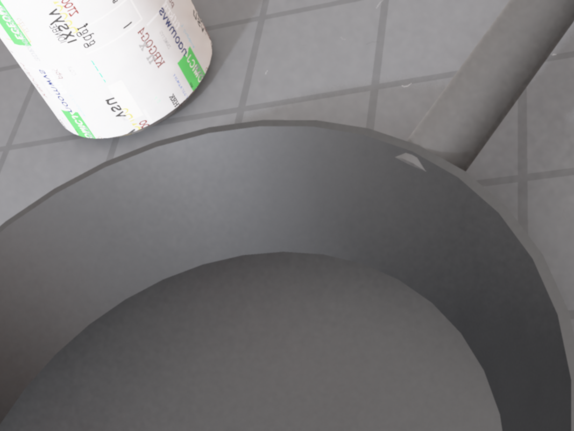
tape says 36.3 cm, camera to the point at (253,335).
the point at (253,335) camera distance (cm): 36.3
